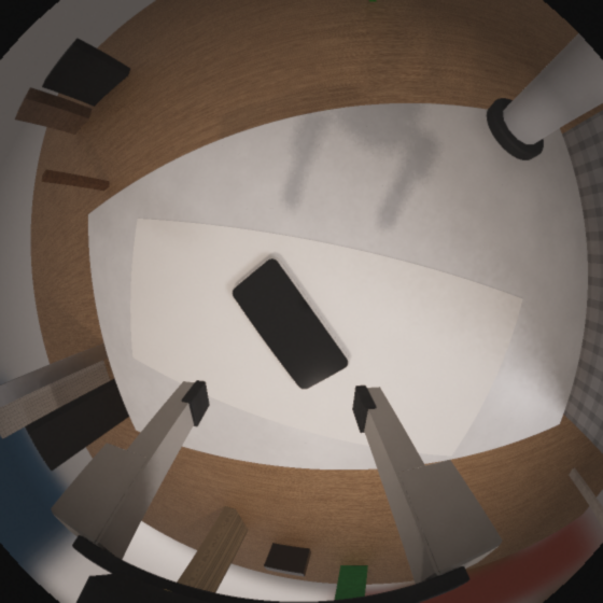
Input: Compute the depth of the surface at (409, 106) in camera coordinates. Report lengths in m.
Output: approx. 0.203m
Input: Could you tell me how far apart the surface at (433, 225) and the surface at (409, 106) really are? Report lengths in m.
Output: approx. 0.158m
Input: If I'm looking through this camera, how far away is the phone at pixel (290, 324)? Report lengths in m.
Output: approx. 0.272m
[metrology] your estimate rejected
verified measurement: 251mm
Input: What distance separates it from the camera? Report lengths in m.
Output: 0.251m
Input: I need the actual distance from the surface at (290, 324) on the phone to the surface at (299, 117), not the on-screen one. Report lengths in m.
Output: approx. 0.235m
